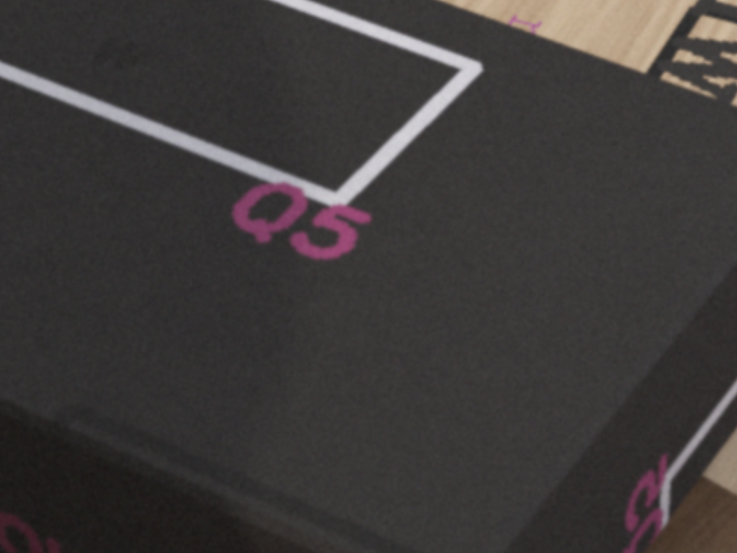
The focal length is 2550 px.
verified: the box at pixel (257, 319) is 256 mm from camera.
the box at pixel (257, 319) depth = 256 mm
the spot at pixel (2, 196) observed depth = 272 mm
